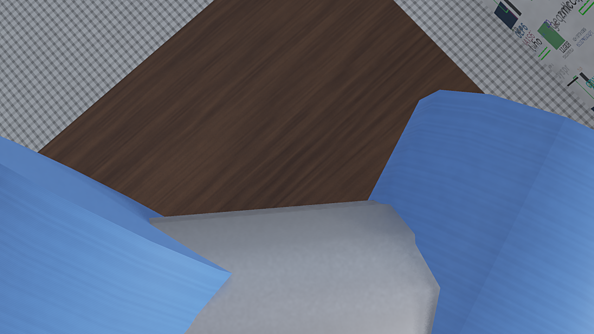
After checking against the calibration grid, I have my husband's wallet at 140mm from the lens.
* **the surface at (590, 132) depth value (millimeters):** 182
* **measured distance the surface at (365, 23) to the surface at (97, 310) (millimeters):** 506
